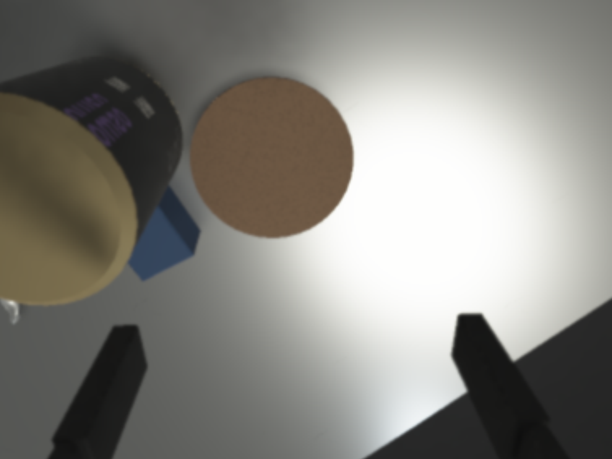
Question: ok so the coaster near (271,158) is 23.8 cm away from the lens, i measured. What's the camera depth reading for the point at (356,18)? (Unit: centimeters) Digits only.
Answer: 21.8

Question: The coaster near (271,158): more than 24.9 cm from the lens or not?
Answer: No

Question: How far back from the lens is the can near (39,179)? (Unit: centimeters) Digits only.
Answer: 13.4

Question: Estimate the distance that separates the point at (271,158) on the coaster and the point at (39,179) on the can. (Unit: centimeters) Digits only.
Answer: 12.2

